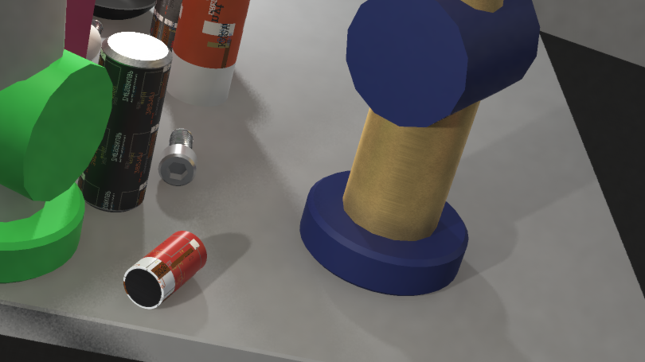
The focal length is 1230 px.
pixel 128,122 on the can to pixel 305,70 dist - 14.8 inches.
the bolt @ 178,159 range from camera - 39 inches.
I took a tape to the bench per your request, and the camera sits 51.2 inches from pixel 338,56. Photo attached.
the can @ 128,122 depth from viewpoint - 35.6 inches.
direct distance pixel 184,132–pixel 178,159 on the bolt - 1.9 inches.
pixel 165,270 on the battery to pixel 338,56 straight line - 19.9 inches.
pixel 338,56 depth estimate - 51.2 inches.
